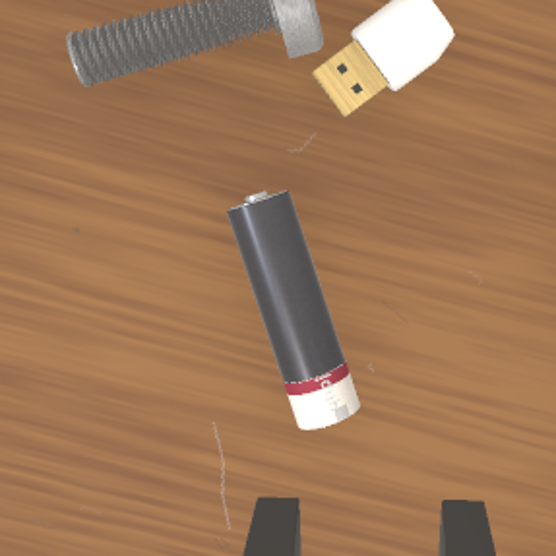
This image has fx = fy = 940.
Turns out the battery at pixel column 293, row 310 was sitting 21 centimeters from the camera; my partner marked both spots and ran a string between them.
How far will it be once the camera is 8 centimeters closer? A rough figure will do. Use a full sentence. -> It works out to 13 centimeters.
